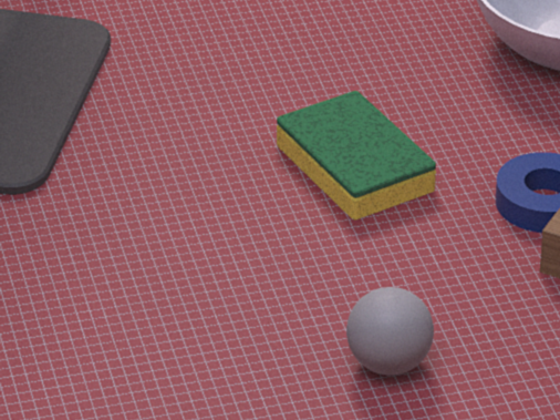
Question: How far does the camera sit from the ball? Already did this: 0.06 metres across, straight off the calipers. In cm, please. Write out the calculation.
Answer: Physical size ~ 6.0 cm, as given
Opposite edges: (346, 330), (433, 330)
Size in pixels = 433 - 346 = 87 px
Focal length ~ 2820 px
Depth = focal length * physical size / size in pixels = 2820 * 6.0 / 87 = 194.5 cm
